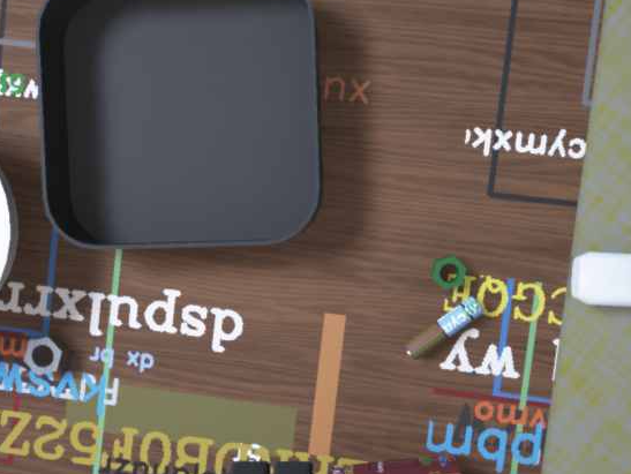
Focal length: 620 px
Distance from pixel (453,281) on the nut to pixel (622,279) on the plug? about 8.3 cm
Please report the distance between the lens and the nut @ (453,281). about 32.3 cm
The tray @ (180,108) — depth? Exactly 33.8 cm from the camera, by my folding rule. 33.8 cm
